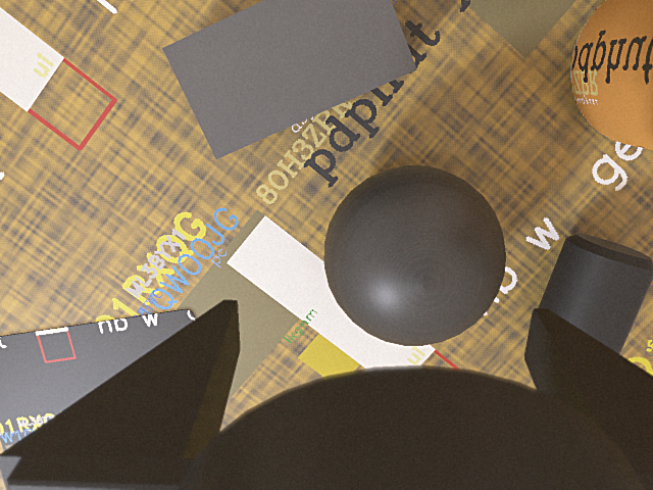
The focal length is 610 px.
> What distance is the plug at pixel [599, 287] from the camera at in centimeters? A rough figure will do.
Approx. 20 centimeters.
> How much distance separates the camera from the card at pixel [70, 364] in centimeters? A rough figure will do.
Approx. 23 centimeters.
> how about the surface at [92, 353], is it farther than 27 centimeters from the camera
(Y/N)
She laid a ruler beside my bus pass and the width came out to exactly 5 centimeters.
N.
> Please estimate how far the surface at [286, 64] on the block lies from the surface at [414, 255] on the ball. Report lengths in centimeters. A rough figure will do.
Approx. 6 centimeters.
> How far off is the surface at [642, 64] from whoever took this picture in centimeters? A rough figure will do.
Approx. 16 centimeters.
